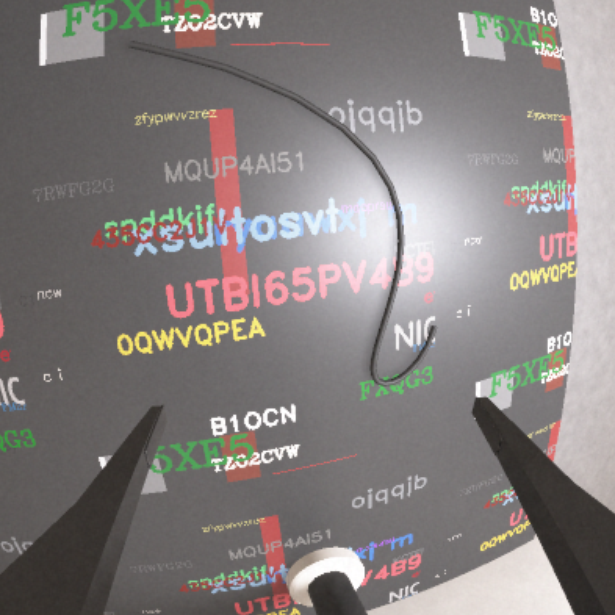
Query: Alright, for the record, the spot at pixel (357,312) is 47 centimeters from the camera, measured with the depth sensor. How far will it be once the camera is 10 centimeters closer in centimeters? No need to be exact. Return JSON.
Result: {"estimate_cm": 37}
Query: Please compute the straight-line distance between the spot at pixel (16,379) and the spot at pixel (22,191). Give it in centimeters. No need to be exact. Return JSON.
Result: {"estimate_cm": 19}
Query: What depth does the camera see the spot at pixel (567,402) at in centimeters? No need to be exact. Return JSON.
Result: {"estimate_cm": 208}
